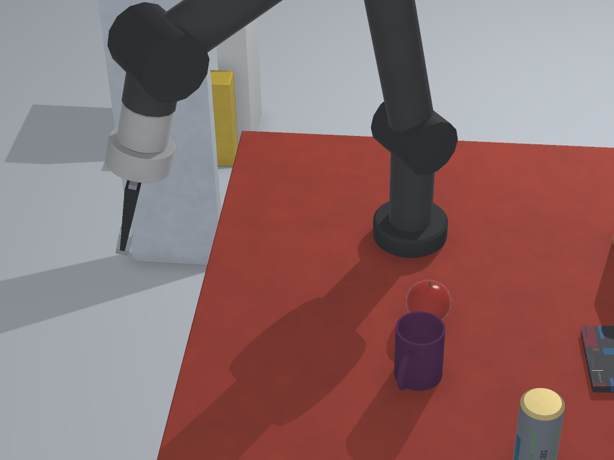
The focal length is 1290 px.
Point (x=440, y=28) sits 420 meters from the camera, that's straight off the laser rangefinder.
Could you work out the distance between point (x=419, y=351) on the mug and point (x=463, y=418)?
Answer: 0.11 meters
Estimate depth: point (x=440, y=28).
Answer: I think there's been a mix-up: it looks like 3.72 meters, not 420 meters.
